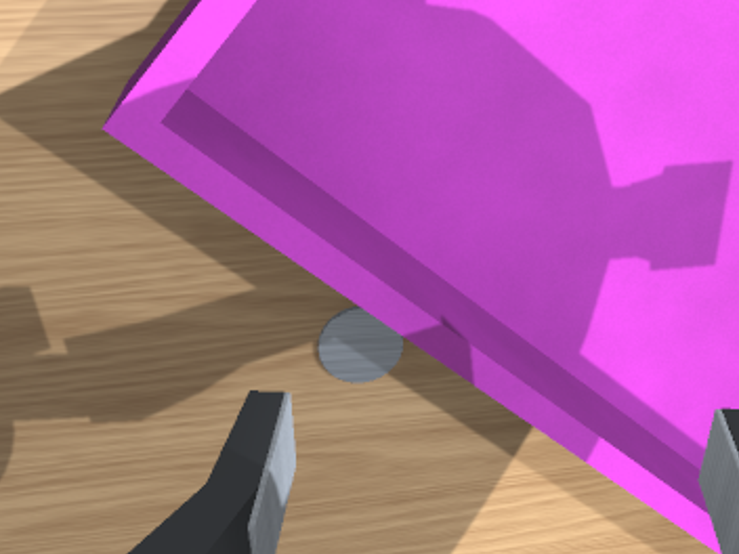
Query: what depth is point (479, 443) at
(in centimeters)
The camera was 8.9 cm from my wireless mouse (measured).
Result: 25
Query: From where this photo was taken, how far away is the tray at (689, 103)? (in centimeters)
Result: 20.9
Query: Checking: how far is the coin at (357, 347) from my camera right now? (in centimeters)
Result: 22.7
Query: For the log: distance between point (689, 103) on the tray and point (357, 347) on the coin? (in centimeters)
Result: 10.6
